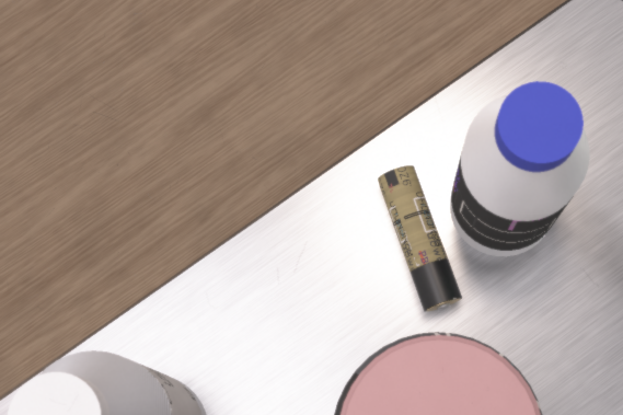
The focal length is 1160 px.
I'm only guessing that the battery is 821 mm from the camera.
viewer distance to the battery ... 515 mm
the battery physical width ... 17 mm
